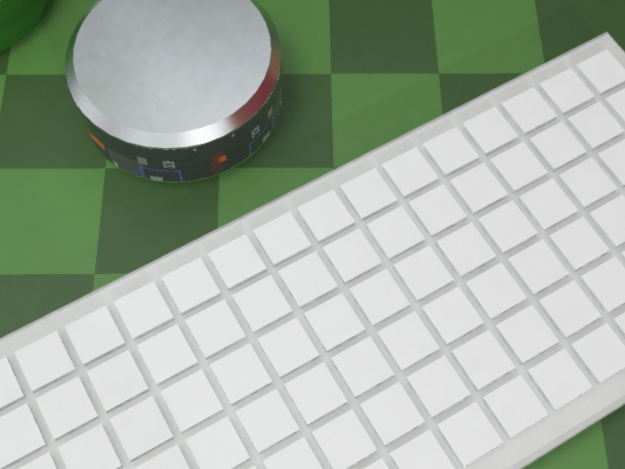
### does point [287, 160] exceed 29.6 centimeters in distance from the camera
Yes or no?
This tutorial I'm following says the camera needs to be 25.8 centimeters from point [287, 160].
yes

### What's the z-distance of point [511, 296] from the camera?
roughly 33.4 centimeters

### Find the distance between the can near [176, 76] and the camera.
roughly 35.1 centimeters

